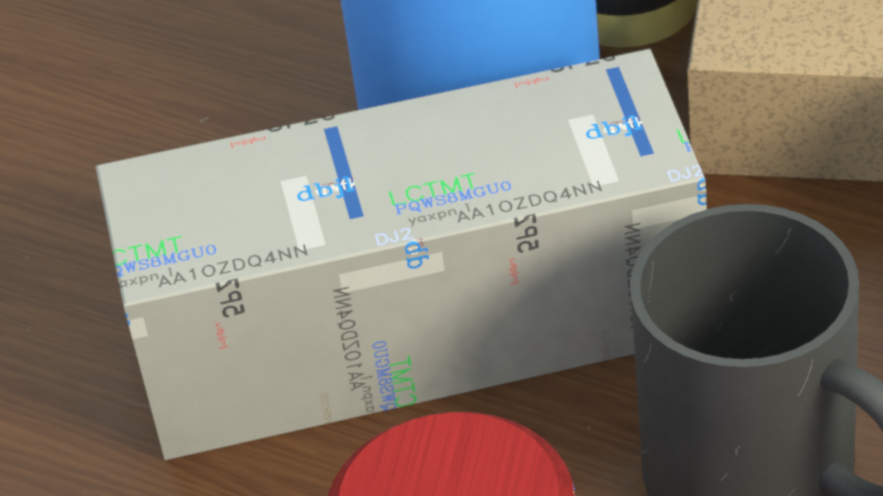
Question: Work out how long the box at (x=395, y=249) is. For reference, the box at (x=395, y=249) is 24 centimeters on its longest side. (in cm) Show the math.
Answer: Real size ~ 24.0 cm (from the question)
So the length is 24.0 cm.
